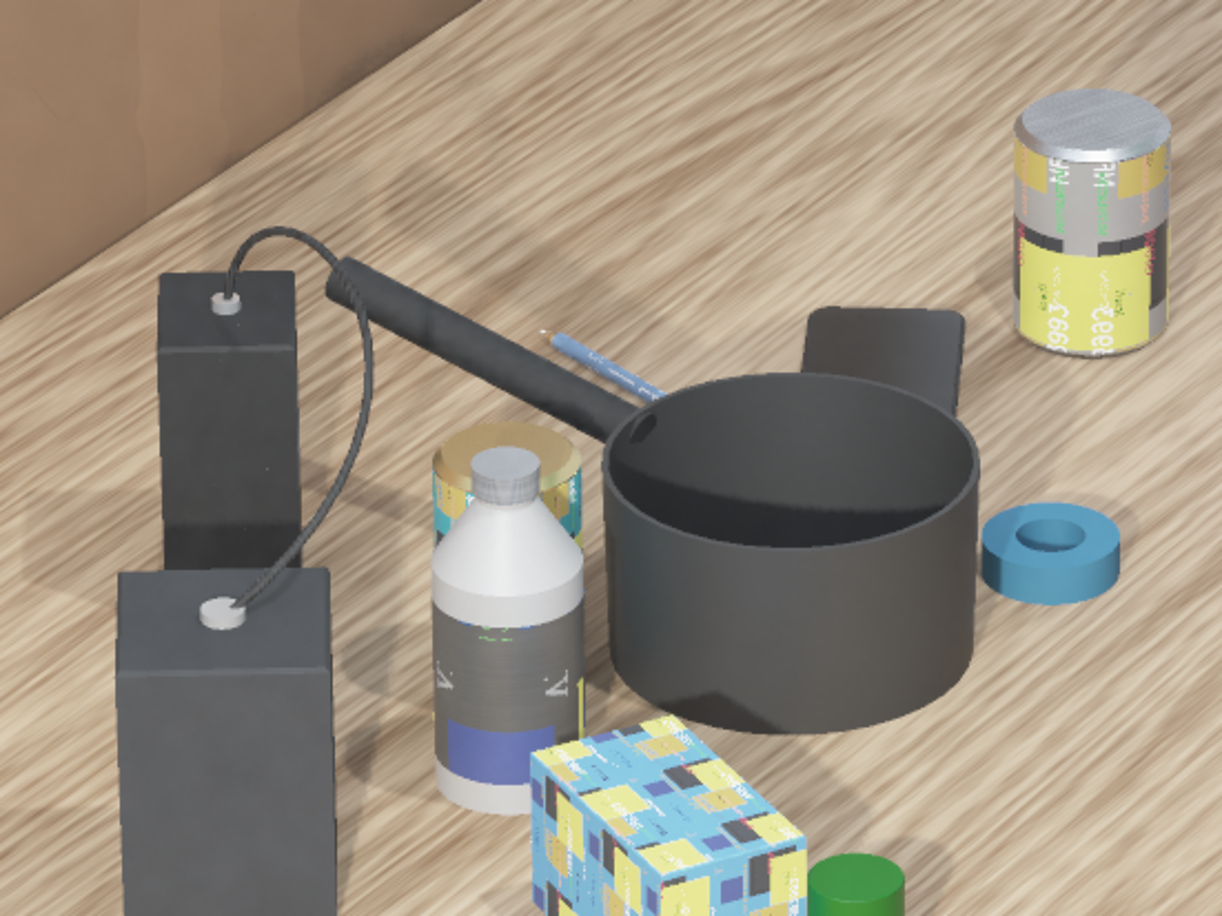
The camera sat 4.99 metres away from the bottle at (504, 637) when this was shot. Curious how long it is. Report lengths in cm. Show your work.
Distance = 499.0 cm (as stated)
Edge pixels: (504, 446), (512, 812)
Apparent span = √((512 − 504)² + (812 − 446)²) = 366 px
Focal length ≈ 11400 px
True span = distance × apparent span / focal length = 499.0 × 366 / 11400 = 16.0 cm
